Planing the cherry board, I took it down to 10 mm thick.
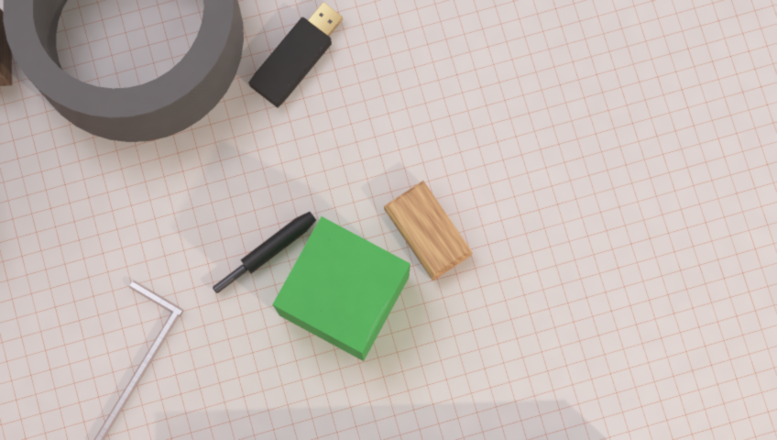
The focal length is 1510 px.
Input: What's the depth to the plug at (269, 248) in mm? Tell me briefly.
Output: 693 mm.
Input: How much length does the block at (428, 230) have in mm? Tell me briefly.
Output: Estimated 41 mm.
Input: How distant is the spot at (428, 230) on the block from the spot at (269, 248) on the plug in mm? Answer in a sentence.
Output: They're about 73 mm apart.
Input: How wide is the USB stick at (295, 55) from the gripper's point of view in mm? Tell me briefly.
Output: Close to 19 mm.
